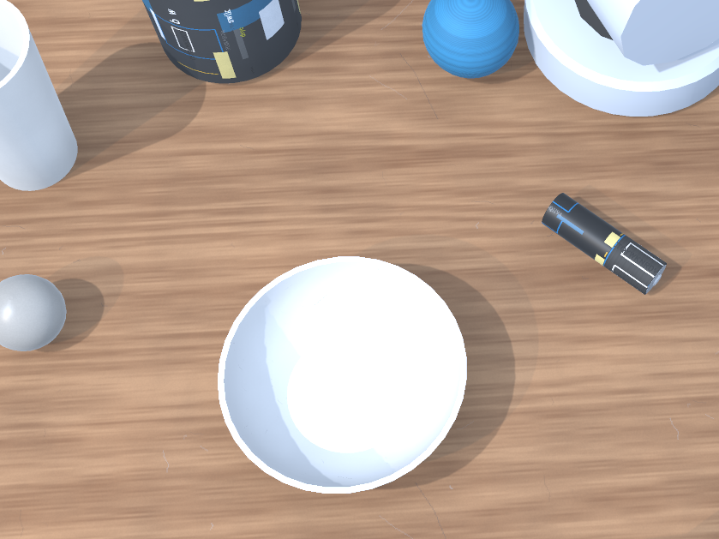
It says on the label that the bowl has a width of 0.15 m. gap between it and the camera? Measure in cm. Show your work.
Physical size ≈ 15.0 cm (your figure)
Opposite edges: (218, 375), (466, 375)
Apparent size = 466 − 218 = 248 px
Focal length ≈ 1120 px
Distance from the camera = focal length × physical size ÷ apparent size = 1120 × 15.0 ÷ 248 = 67.7 cm
